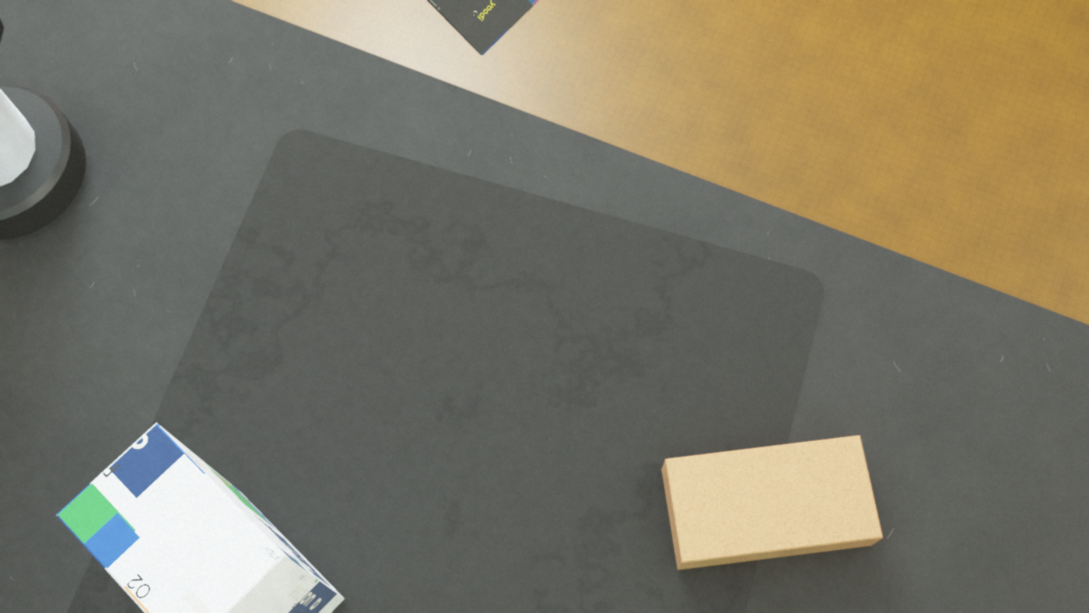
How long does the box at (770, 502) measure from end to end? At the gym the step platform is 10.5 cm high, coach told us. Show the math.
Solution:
Distance ≈ 68.6 cm
Edges: (668, 514), (871, 489)
Size in pixels = sqrt((871 - 668)^2 + (514 - 489)^2) = 205 px
Focal length ≈ 1170 px
Physical size = distance * size in pixels / focal length = 68.6 * 205 / 1170 = 12.0 cm
